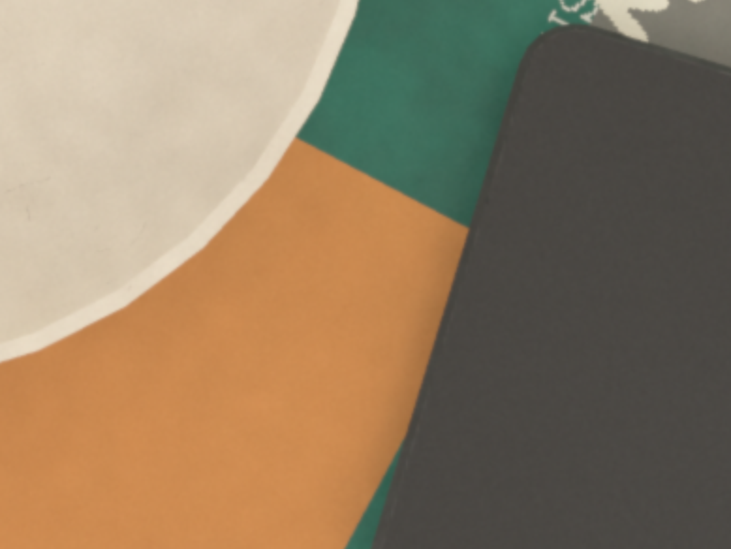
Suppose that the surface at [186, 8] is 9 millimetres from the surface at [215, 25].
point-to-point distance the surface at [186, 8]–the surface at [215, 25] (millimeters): 9
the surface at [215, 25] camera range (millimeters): 906
